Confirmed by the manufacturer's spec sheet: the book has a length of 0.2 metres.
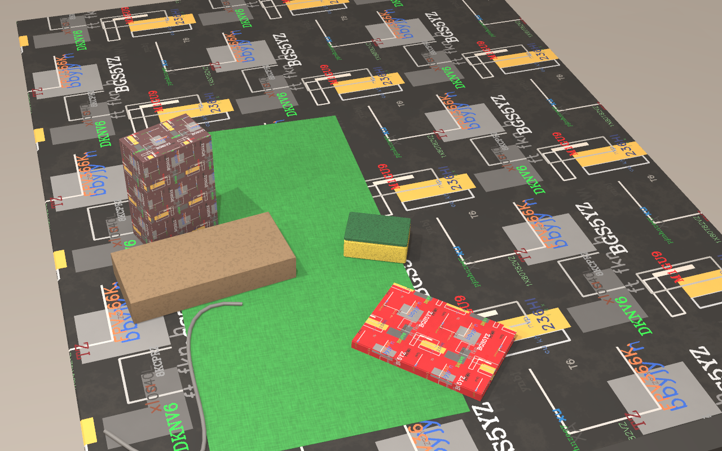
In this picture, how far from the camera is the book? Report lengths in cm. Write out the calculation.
Physical size = 20.0 cm (your figure)
Opposite edges: (372, 312), (500, 366)
Apparent size = sqrt((500 - 372)^2 + (366 - 312)^2) = 139 px
Focal length: about 990 px
Depth = focal length * physical size / apparent size = 990 * 20.0 / 139 = 142.4 cm
